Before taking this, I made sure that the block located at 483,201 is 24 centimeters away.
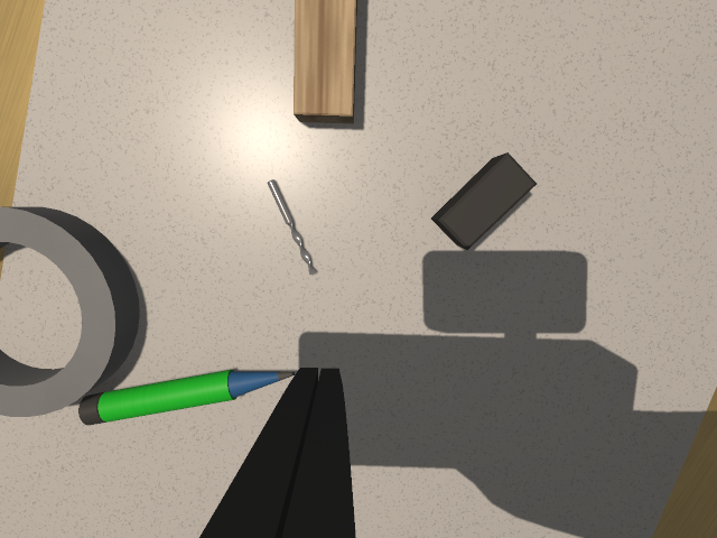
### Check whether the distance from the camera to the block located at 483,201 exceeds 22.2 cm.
yes

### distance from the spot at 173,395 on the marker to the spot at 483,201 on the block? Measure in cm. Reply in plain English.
It comes to 22.2 cm.

